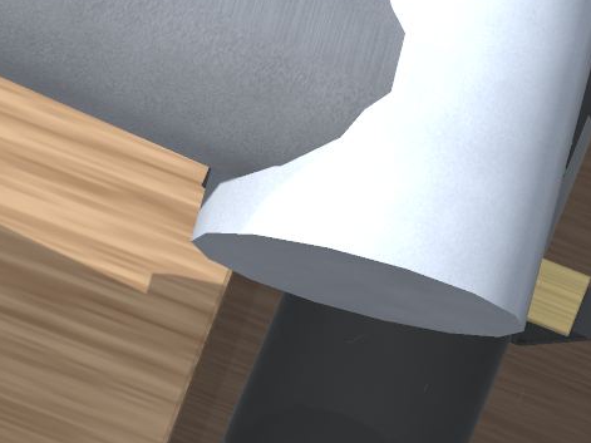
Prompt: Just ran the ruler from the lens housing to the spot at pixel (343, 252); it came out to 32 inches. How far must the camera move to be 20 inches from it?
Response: 12 inches

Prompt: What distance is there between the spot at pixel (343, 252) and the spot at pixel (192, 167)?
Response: 25.1 inches

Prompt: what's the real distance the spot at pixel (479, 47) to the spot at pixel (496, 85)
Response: 0.6 inches

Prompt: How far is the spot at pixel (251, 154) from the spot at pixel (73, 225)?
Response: 24.6 inches

